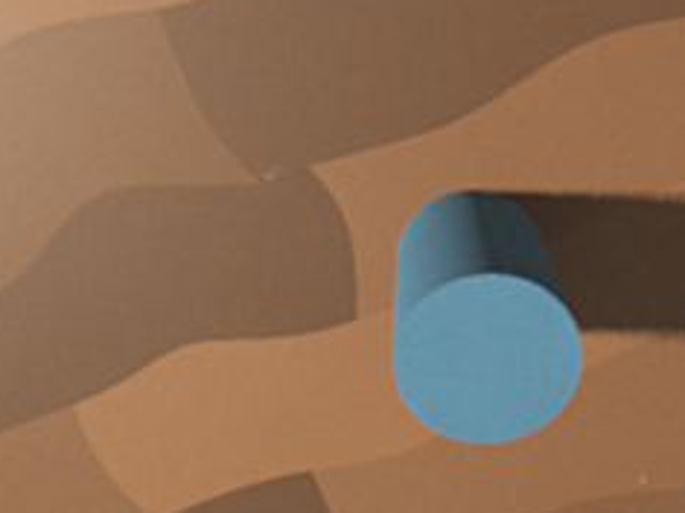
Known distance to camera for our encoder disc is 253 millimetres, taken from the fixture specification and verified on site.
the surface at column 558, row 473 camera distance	252 millimetres.
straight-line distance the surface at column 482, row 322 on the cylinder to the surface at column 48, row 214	121 millimetres.
